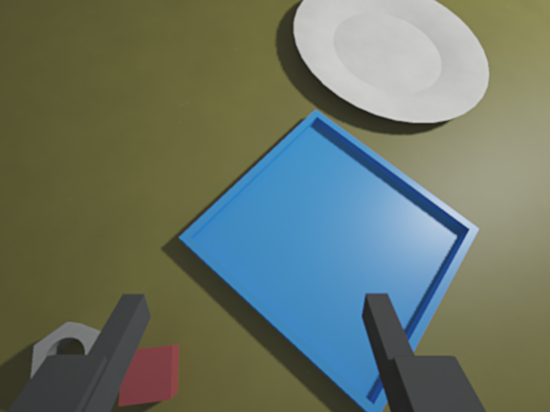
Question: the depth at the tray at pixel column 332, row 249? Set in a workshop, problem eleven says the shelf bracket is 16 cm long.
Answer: About 27.5 cm.

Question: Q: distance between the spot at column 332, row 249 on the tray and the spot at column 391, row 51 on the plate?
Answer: Roughly 28.6 cm.

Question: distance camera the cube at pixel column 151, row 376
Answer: Around 19.4 cm.

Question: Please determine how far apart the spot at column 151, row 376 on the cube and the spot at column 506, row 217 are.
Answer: Approximately 35.5 cm.

